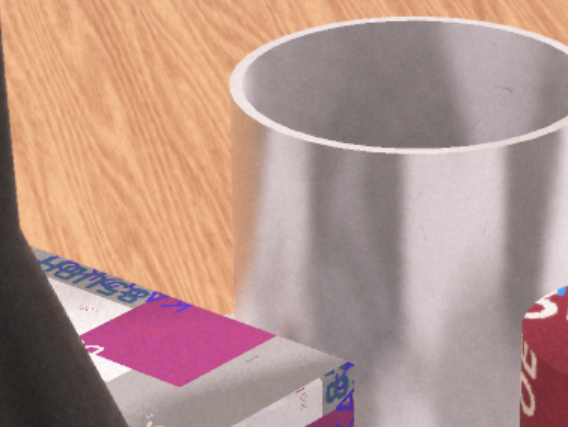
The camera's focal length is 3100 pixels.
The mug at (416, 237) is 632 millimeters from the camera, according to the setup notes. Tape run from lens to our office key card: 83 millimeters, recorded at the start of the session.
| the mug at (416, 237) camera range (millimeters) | 632 |
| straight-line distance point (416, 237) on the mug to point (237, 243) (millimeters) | 50 |
